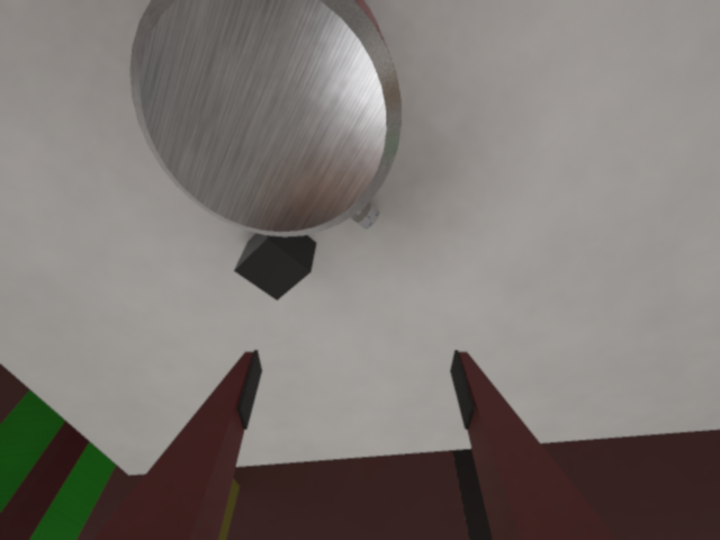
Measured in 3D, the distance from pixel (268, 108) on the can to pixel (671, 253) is 29 cm.
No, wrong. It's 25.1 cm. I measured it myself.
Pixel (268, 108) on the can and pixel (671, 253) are 25.1 cm apart.
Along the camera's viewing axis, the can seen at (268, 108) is 7.5 cm out.
